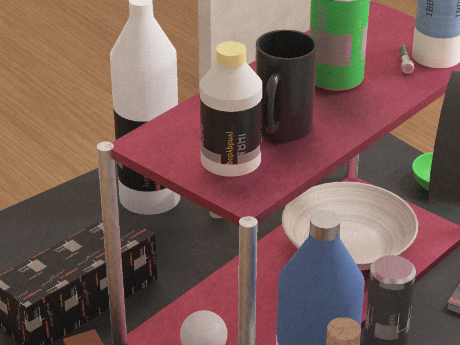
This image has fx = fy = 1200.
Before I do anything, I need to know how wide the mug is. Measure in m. 0.06 m
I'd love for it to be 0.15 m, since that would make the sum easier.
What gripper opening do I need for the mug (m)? 0.06 m
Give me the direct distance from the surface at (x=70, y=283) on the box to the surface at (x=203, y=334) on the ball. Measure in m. 0.18 m
